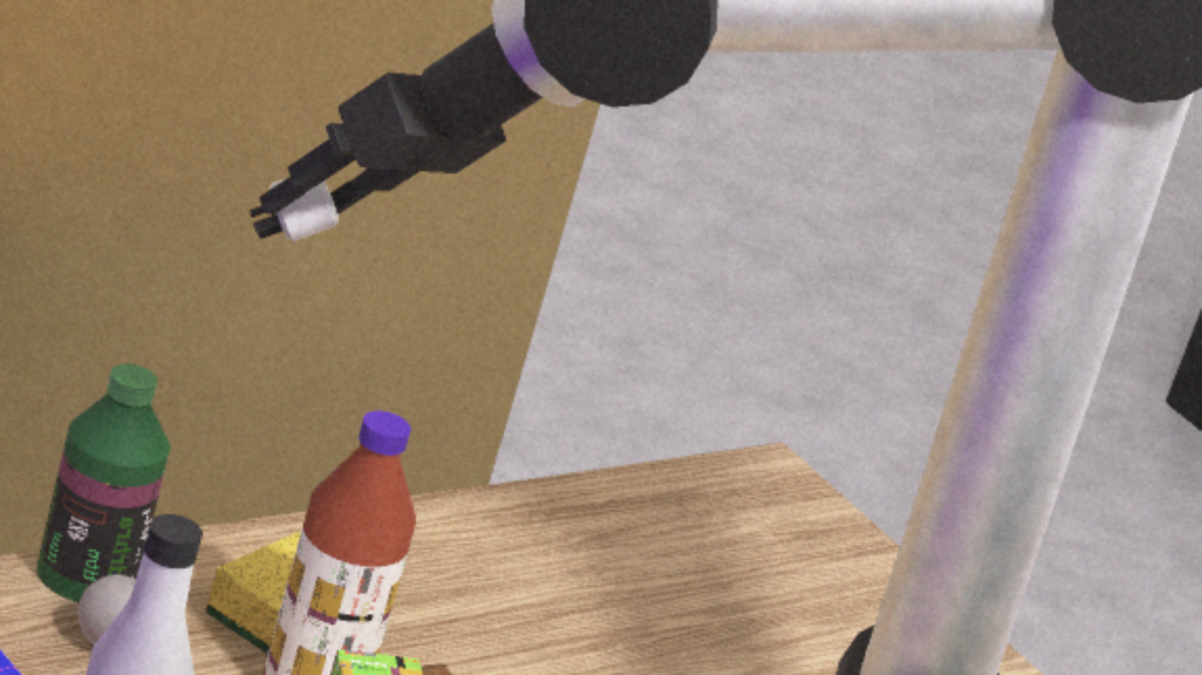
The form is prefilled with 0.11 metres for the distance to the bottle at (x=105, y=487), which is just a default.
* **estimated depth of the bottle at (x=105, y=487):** 2.59 metres
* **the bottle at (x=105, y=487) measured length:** 0.16 metres
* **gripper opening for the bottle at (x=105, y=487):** 0.06 metres
